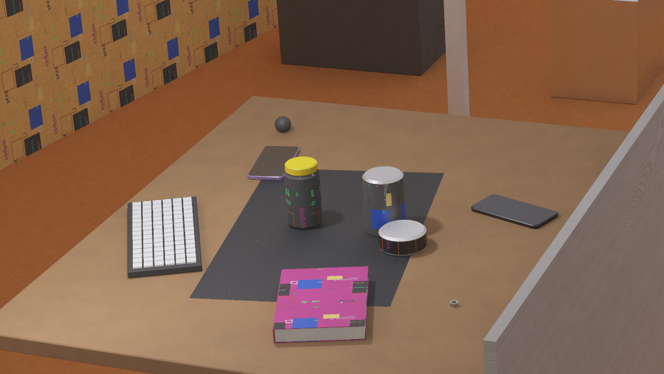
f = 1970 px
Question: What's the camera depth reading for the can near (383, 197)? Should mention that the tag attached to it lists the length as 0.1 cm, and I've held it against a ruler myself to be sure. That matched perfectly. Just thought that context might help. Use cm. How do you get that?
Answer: 0.1 cm can't be right, so I'll go by the picture.
Real size ≈ 10.3 cm
Edges: (382, 166), (385, 223)
Apparent size = √((385 - 382)² + (223 - 166)²) = 57 px
Depth = focal length · real size / apparent size = 1970 · 10.3 / 57 = 356.0 cm
